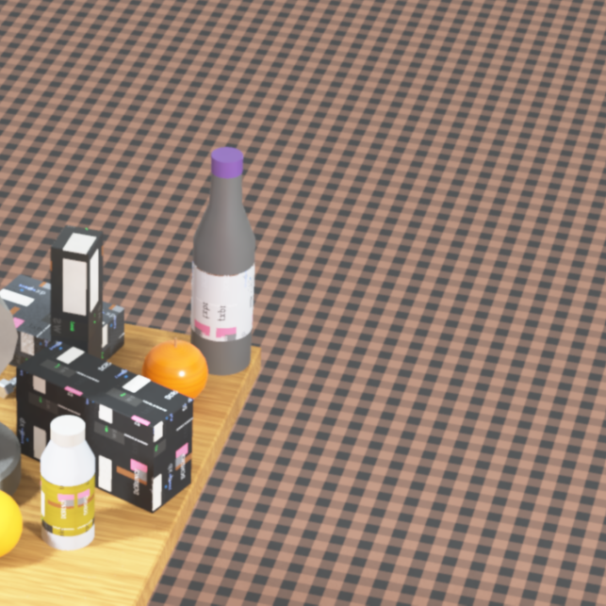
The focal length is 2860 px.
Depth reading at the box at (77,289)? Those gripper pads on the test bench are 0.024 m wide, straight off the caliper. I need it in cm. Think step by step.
Physical size ≈ 4.8 cm
Edge pixels: (50, 292), (101, 292)
Size in the image = 101 - 50 = 51 px
Depth = focal length * physical size / size in the image = 2860 * 4.8 / 51 = 269.2 cm
